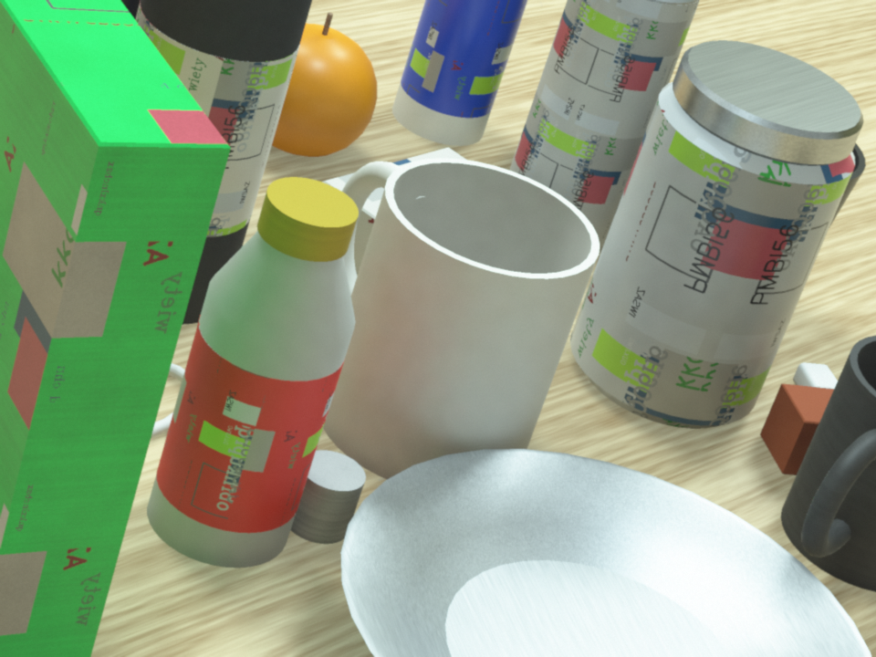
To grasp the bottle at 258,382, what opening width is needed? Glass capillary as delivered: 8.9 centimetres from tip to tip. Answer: 4.8 centimetres
